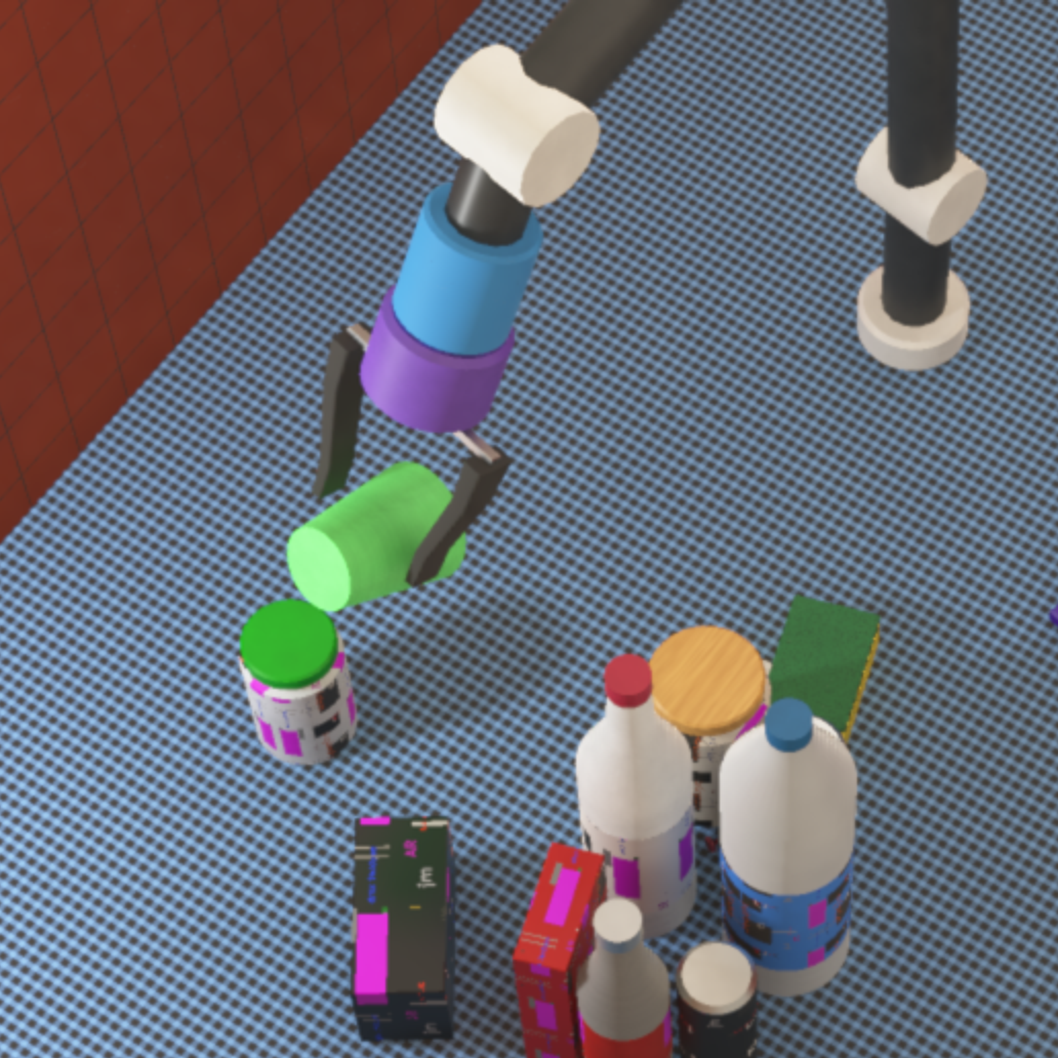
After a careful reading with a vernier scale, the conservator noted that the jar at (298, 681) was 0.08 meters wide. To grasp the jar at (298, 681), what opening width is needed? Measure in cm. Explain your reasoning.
Actual size = 8.0 cm (as stated)
So the width is 8.0 cm.
